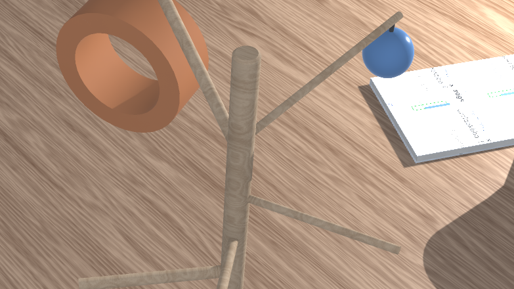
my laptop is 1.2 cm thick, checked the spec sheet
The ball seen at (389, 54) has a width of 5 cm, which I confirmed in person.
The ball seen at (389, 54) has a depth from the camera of 101.7 cm.
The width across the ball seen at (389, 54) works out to 5 cm.
